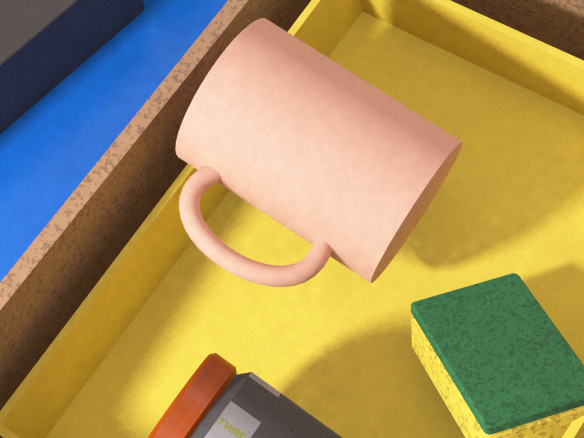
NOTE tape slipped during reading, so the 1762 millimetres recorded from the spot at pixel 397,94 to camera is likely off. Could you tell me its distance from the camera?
Maybe 746 millimetres.

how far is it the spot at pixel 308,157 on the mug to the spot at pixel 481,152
Estimated: 130 millimetres.

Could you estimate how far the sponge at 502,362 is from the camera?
Somewhere near 614 millimetres.

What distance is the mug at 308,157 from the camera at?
It's about 628 millimetres away.

